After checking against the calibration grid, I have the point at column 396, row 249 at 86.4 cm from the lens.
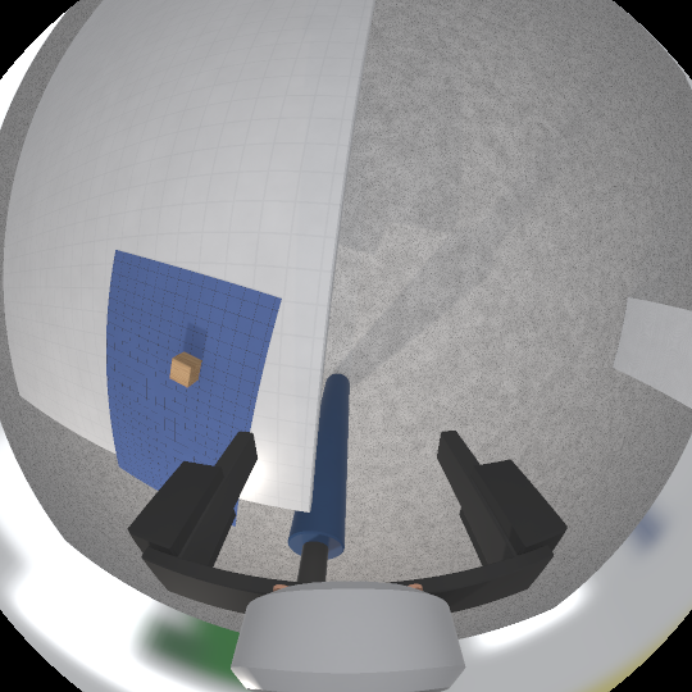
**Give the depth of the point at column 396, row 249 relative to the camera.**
86.4 cm

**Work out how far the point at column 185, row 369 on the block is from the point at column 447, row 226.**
89.9 cm

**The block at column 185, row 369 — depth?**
26 cm

